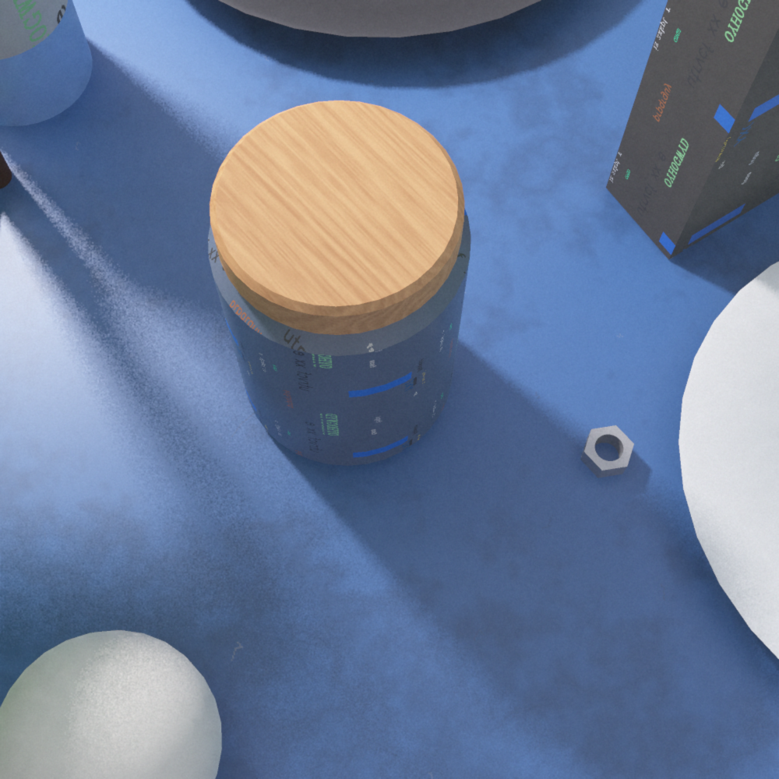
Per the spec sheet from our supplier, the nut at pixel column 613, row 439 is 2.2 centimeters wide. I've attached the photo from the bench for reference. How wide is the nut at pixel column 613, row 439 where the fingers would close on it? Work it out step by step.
Physical size = 2.2 cm, as given
So the width is 2.2 cm.
